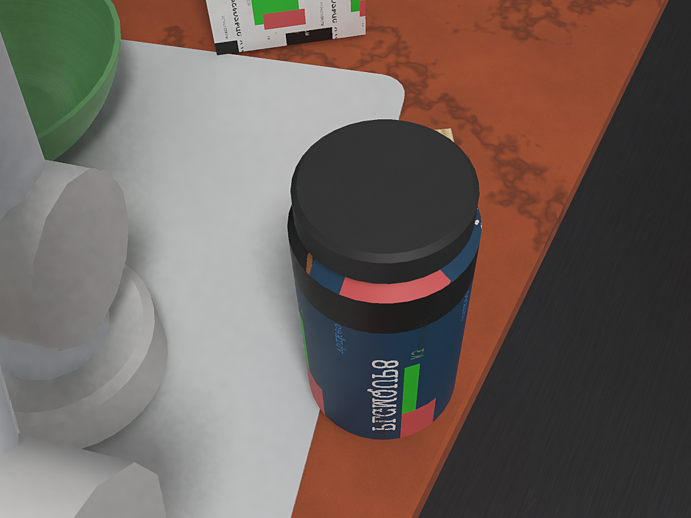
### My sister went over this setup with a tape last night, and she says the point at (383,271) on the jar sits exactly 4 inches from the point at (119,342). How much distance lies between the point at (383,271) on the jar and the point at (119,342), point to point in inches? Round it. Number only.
4

